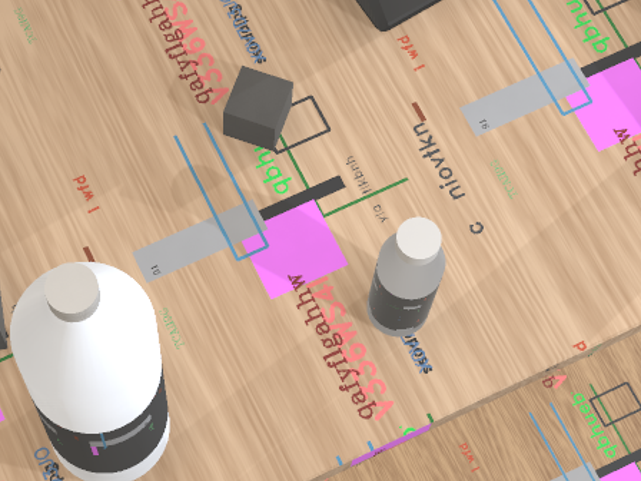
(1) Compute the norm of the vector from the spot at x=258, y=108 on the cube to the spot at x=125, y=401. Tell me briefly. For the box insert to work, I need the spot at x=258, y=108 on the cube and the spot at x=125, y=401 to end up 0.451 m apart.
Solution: It comes to 0.33 m.
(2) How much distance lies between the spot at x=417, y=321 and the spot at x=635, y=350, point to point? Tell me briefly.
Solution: roughly 0.793 m
